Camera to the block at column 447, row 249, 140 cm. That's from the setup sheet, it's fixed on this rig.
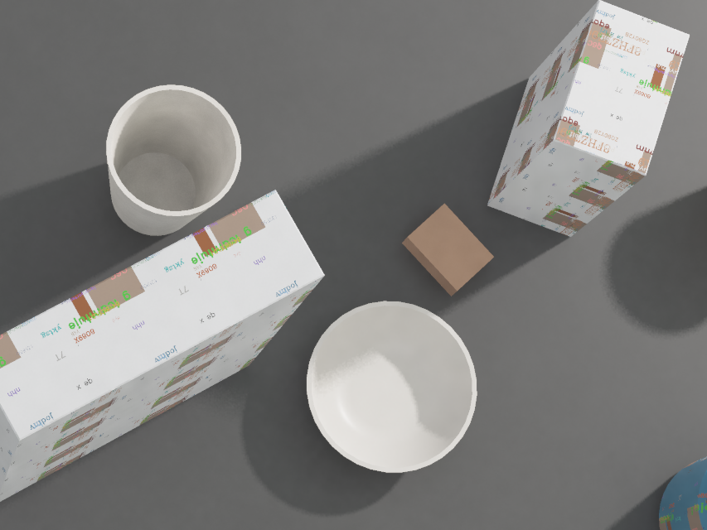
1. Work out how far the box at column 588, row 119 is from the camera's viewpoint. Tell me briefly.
129 cm from the camera.
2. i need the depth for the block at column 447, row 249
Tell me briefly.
140 cm.
